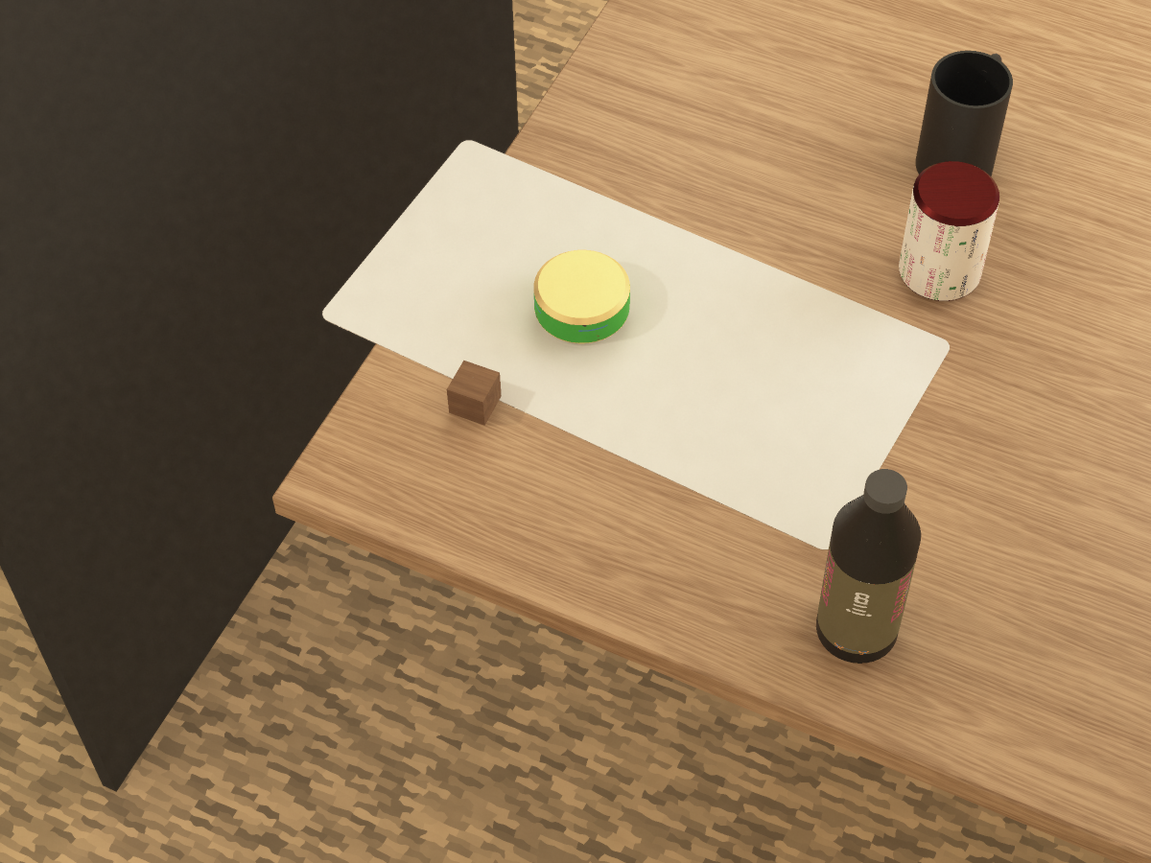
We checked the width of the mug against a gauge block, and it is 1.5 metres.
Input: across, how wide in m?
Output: 1.5 metres can't be right. It looks like about 0.07 metres.
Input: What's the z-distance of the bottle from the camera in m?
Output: 1.47 metres
